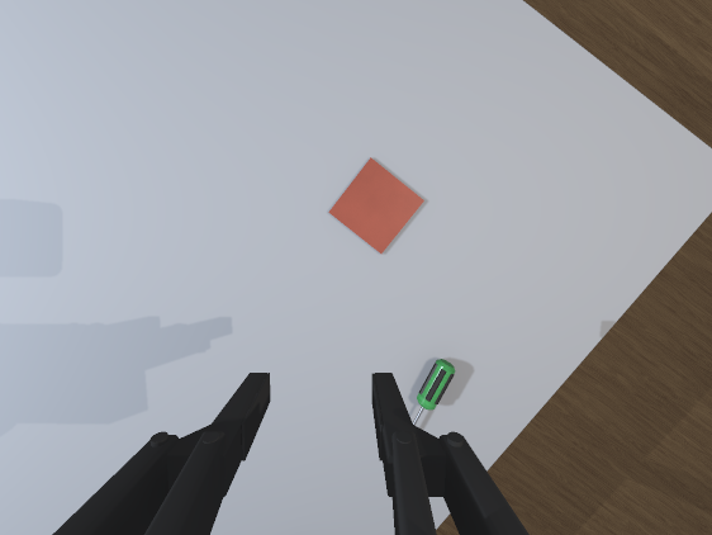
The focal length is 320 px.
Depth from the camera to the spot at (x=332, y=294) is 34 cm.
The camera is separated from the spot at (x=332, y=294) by 34 cm.
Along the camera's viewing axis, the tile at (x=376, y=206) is 32 cm out.
